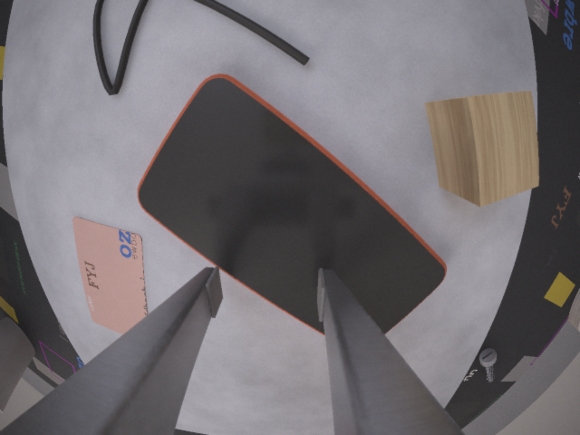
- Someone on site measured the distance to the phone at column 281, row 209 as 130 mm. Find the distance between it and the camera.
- 130 mm
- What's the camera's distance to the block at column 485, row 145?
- 87 mm
